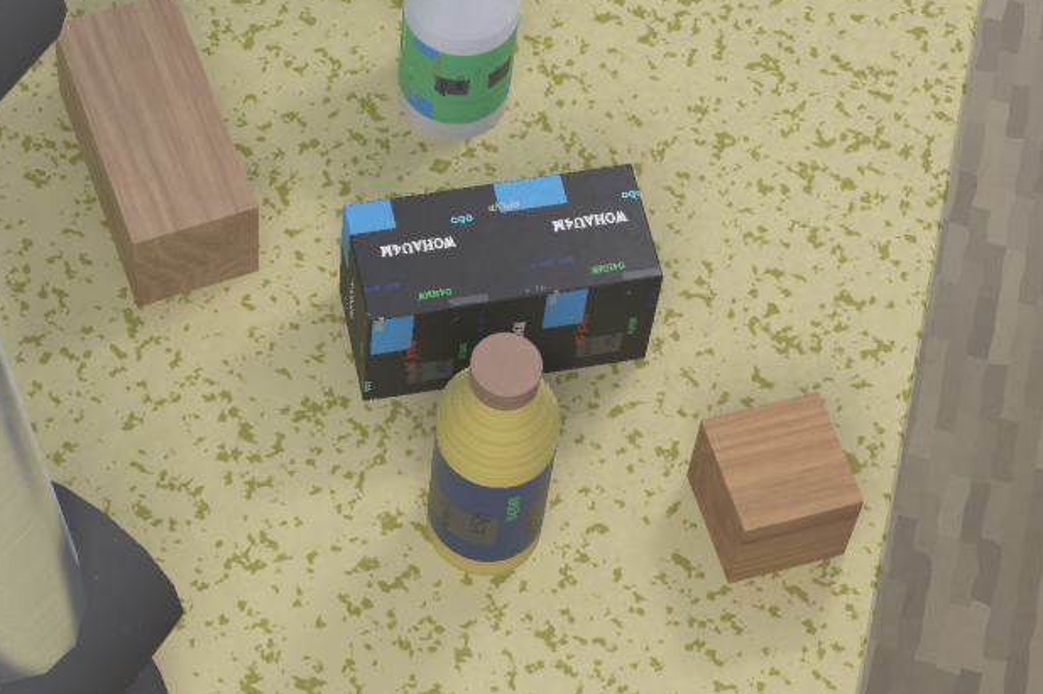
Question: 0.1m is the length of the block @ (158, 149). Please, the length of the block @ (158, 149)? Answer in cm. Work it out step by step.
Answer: Actual size: about 10.0 cm (given)
So the length is 10.0 cm.
